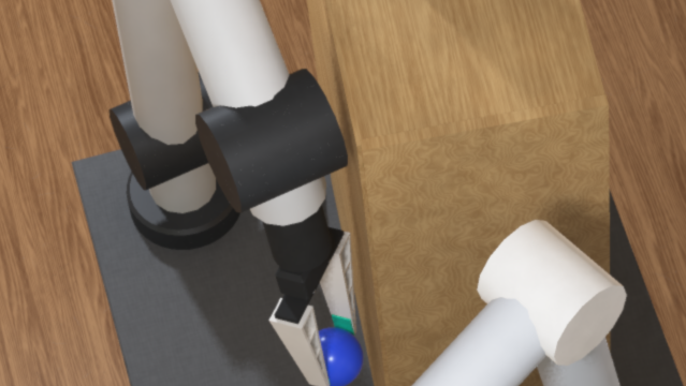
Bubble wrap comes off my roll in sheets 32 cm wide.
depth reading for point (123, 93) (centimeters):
448
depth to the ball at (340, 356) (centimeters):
285
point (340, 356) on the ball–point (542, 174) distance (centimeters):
31
